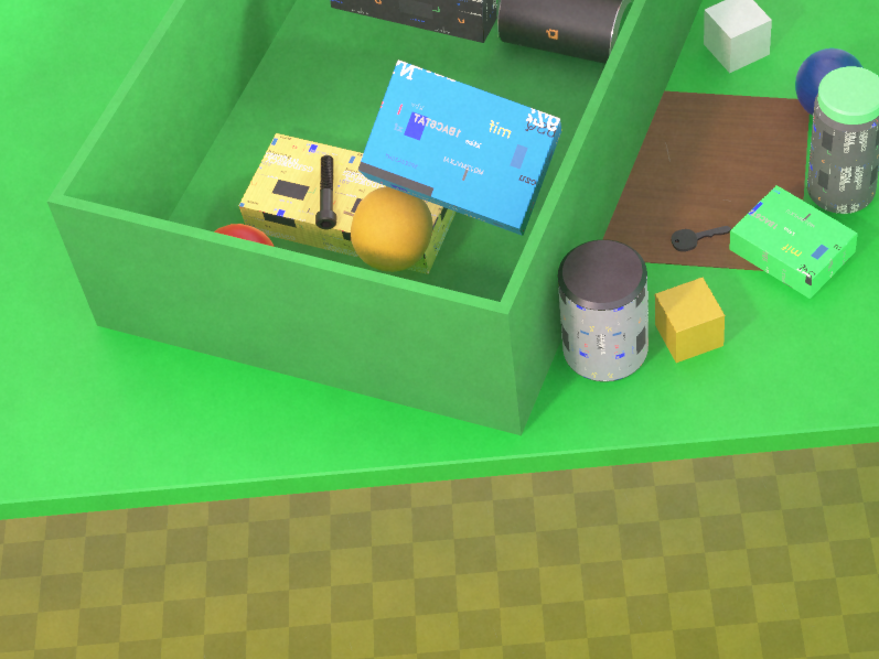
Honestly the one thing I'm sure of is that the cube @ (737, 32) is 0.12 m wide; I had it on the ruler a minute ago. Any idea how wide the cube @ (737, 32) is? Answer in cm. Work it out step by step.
Actual size = 12.0 cm (from the question)
Answer: 12.0 cm
